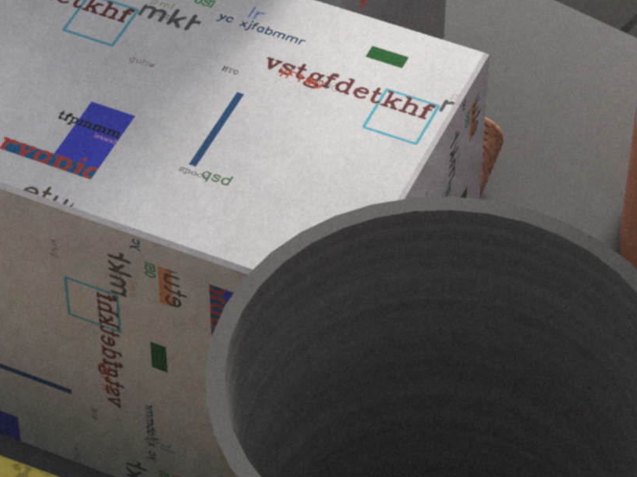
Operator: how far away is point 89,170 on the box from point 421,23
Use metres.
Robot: 0.134 m
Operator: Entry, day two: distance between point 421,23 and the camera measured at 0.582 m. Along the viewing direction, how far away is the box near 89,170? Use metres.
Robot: 0.469 m
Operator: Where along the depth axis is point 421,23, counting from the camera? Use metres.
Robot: 0.582 m
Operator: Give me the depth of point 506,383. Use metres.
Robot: 0.454 m
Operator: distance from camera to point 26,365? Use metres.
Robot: 0.505 m
